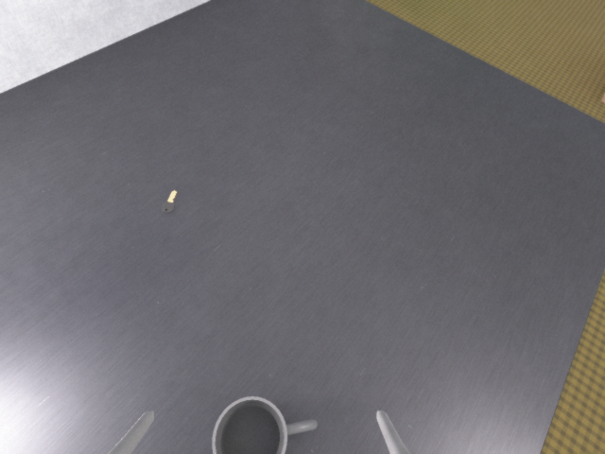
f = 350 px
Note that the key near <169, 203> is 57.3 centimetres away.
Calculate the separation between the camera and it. 57.3 centimetres
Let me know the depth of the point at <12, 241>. around 51.5 centimetres
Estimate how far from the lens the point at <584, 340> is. around 120.6 centimetres
